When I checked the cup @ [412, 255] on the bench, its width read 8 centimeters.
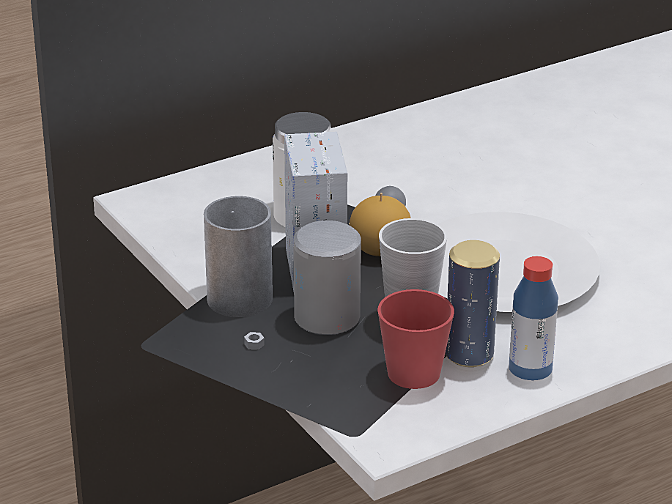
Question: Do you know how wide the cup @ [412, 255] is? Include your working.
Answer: Real size = 8.0 cm (given)
No estimate is needed, so the answer is 8.0 cm.
